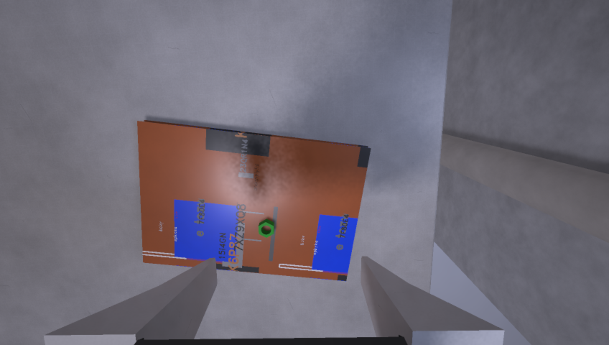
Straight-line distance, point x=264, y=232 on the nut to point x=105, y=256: 16 centimetres.
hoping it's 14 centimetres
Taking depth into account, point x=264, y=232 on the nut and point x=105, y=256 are 16 centimetres apart.
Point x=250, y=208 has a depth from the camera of 23 centimetres.
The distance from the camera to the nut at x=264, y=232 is 23 centimetres.
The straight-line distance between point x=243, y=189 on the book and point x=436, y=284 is 128 centimetres.
